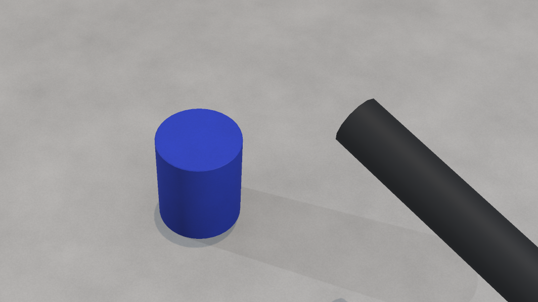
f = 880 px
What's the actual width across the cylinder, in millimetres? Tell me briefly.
Just about 41mm.
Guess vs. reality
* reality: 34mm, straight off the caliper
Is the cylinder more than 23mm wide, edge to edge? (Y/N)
Y
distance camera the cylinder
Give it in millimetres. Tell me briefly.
340mm from the camera.
